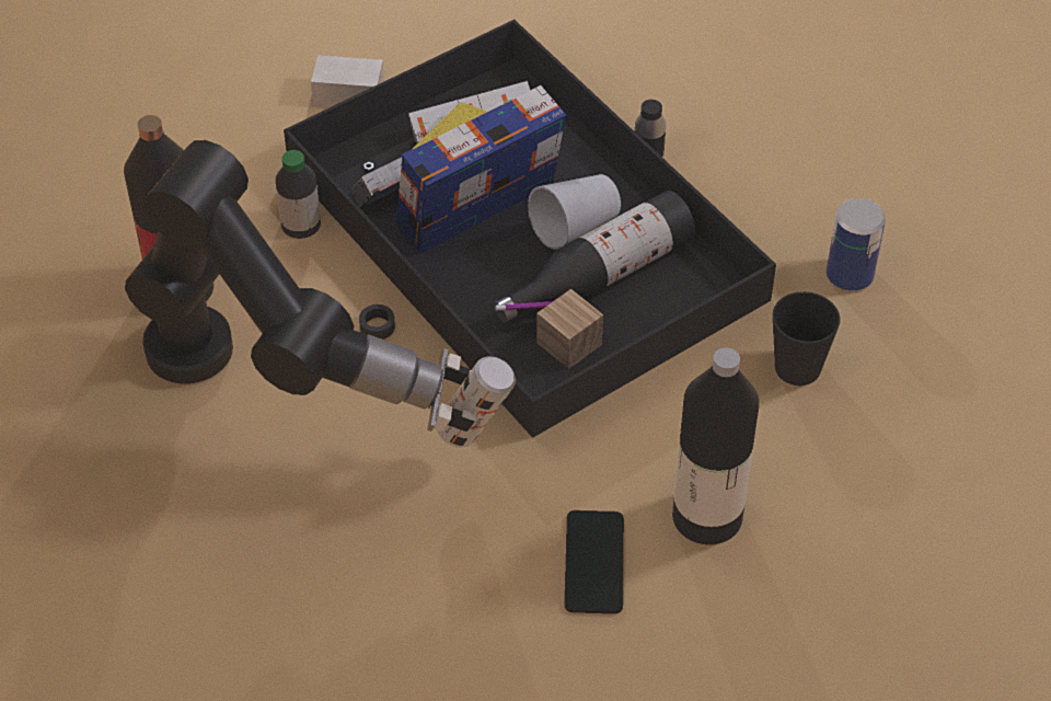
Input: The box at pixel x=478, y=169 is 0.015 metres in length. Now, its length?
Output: About 0.25 metres, going by the photo. Is 0.015 metres a typo?
